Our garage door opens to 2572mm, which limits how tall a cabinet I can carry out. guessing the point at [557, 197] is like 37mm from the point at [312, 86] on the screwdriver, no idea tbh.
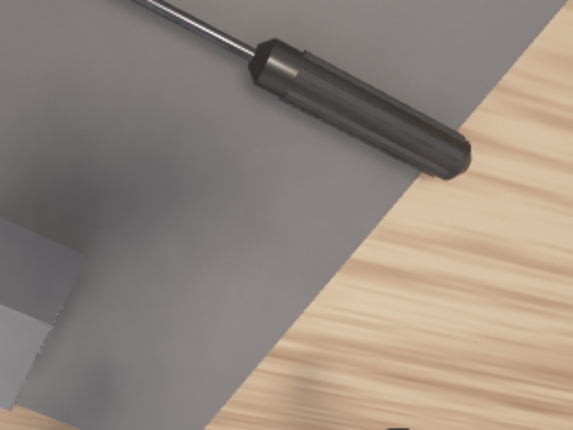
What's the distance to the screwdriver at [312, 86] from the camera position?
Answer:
The camera is 123mm from the screwdriver at [312, 86].
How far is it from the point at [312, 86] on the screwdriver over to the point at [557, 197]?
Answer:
Around 81mm, point to point.
